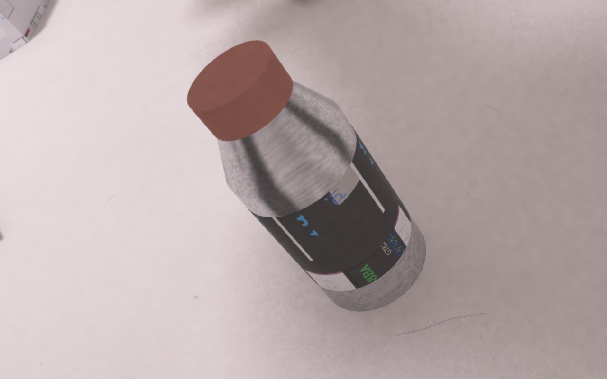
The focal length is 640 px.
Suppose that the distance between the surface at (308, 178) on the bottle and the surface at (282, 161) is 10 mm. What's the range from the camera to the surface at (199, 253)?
324 mm
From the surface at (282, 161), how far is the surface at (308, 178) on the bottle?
10 mm
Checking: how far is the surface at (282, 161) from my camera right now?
197 mm
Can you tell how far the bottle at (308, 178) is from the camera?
199 mm
